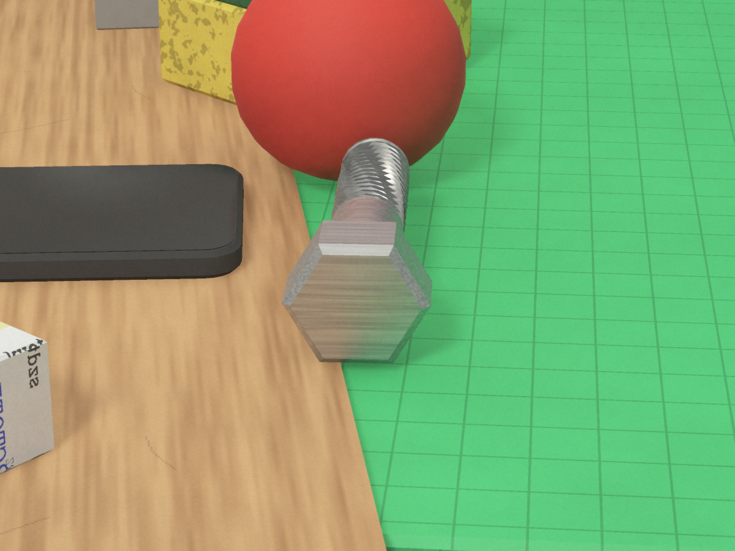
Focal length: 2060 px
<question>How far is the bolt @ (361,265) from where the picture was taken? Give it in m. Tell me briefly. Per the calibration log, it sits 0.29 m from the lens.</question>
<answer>From what you told me, 0.29 m.</answer>
